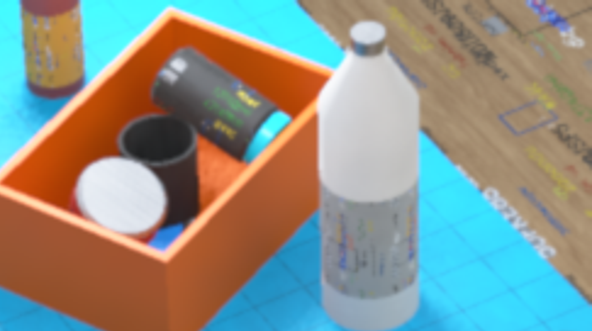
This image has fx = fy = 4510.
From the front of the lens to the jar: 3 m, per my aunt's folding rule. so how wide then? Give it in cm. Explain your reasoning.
Depth = 300.0 cm, as given
Edges: (200, 133), (236, 81)
Span in pixels = √((236 - 200)² + (133 - 81)²) = 63 px
Real span = depth × span in pixels / focal length = 300.0 × 63 / 4510 = 4.2 cm
